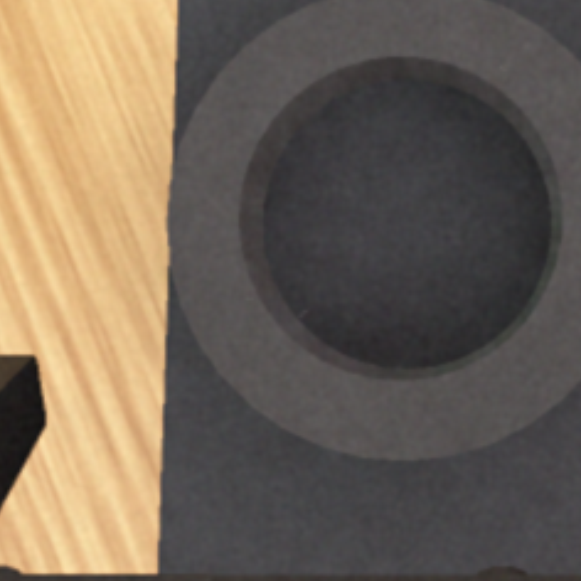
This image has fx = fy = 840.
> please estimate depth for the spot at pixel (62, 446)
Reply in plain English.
The range from the camera to the spot at pixel (62, 446) is 23.8 centimetres.
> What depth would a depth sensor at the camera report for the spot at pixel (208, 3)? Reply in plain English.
Relative to the camera, the spot at pixel (208, 3) sits at a depth of 22.7 centimetres.
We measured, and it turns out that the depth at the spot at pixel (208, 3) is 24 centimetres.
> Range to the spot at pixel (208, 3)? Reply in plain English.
Along the camera's viewing axis, the spot at pixel (208, 3) is 24 centimetres out.
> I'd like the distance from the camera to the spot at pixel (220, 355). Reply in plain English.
The camera sees the spot at pixel (220, 355) at a depth of 21.5 centimetres.
